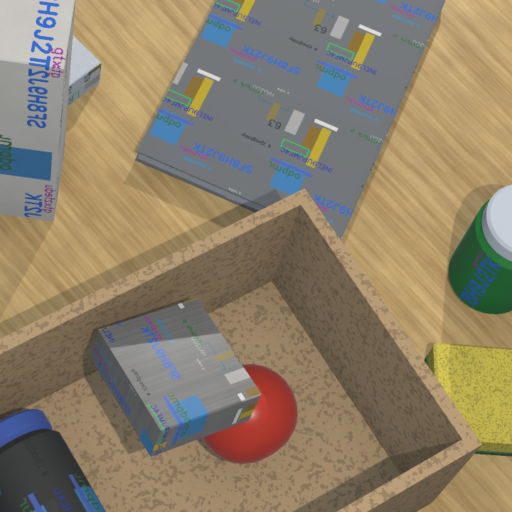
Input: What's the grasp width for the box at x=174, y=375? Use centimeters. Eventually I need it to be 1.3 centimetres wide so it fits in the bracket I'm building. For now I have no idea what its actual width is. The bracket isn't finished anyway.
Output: 8 centimetres
